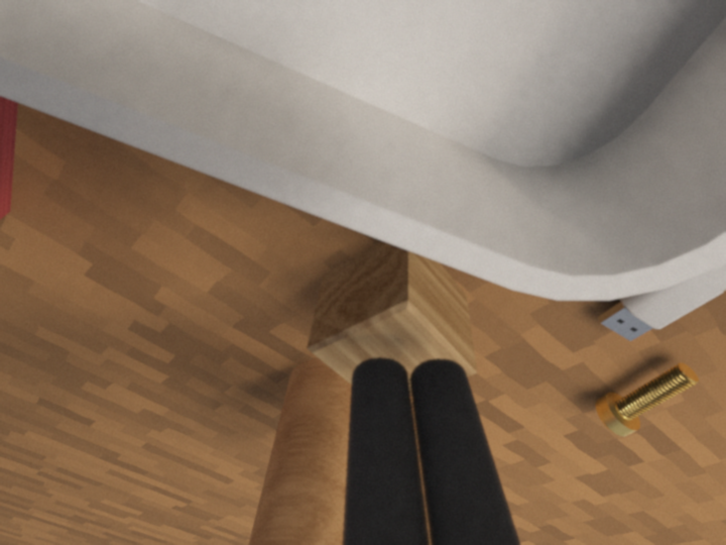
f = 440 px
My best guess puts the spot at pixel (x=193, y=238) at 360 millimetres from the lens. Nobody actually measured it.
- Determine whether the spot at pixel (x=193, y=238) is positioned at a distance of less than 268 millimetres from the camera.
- yep
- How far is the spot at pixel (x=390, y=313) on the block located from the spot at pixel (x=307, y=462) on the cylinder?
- 65 millimetres
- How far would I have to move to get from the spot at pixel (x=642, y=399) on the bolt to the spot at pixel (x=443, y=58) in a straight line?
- 136 millimetres
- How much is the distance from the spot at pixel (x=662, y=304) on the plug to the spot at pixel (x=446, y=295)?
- 63 millimetres
